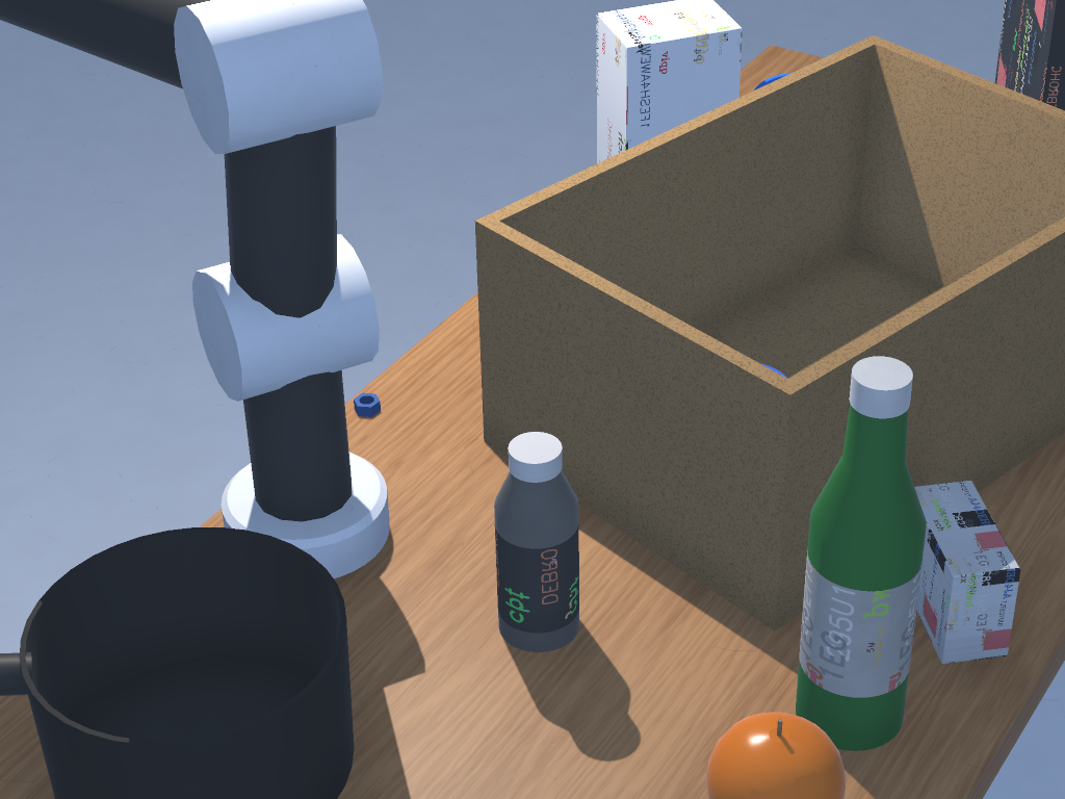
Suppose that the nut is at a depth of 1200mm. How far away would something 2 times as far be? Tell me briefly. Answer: That would be 2400mm.
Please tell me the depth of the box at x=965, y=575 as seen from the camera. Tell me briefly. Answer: The box at x=965, y=575 is at a depth of 987mm.
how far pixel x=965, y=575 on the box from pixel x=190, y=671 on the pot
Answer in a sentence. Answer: Measured in 3D, the distance from pixel x=965, y=575 on the box to pixel x=190, y=671 on the pot is 387mm.
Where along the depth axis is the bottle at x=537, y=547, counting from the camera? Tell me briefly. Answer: The depth of the bottle at x=537, y=547 is 993mm.
